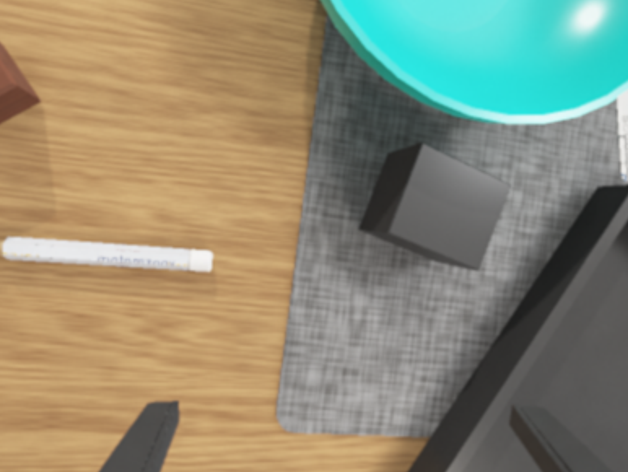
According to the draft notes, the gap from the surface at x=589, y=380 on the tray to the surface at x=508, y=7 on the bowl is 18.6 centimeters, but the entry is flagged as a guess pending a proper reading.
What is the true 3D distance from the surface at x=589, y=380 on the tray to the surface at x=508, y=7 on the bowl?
21.4 centimeters
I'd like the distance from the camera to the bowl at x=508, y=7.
23.8 centimeters
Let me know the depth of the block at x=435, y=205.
19.7 centimeters
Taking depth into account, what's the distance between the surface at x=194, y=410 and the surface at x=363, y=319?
9.6 centimeters
